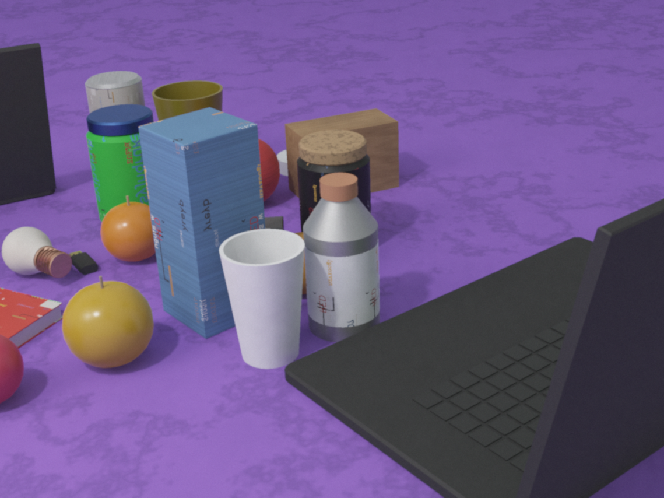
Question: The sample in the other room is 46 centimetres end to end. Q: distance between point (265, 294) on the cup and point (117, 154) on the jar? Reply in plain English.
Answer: Looks like 33 centimetres.

